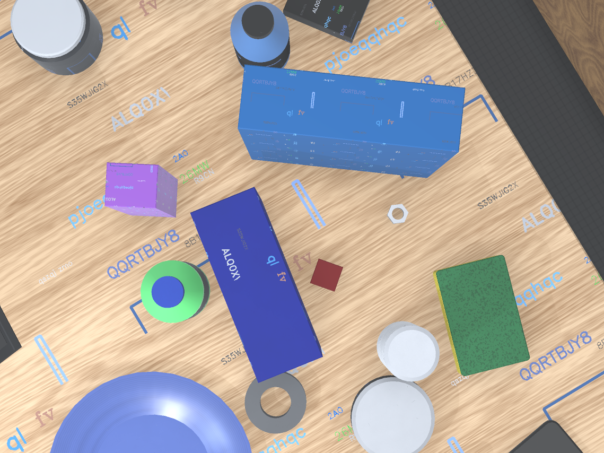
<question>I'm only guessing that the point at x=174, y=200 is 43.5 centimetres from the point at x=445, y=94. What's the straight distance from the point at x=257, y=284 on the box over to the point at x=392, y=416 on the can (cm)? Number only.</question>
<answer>24.8</answer>
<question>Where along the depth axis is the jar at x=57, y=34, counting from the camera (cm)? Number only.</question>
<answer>131.3</answer>
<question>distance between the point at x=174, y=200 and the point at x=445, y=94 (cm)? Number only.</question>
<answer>37.5</answer>
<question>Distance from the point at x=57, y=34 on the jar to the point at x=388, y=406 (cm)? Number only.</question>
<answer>49.5</answer>
